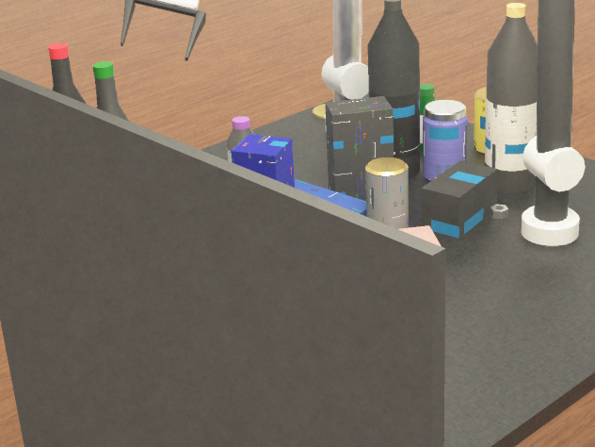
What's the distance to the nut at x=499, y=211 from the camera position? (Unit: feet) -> The nut at x=499, y=211 sits about 6.1 feet away.
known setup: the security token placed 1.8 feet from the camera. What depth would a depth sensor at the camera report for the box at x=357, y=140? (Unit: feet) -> It's about 6.2 feet away.
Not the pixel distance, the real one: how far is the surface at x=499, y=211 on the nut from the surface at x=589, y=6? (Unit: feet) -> 13.5 feet
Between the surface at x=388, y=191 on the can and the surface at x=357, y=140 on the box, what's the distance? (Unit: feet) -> Roughly 0.5 feet.
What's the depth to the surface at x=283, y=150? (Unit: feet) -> Somewhere near 5.6 feet.
